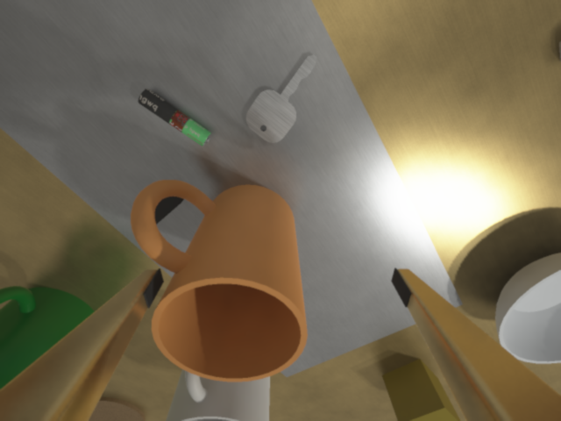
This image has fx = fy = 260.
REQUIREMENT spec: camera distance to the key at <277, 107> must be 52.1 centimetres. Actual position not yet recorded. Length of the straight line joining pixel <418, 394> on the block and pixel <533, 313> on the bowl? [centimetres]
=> approximately 13.7 centimetres
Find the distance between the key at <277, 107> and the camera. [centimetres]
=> approximately 16.2 centimetres
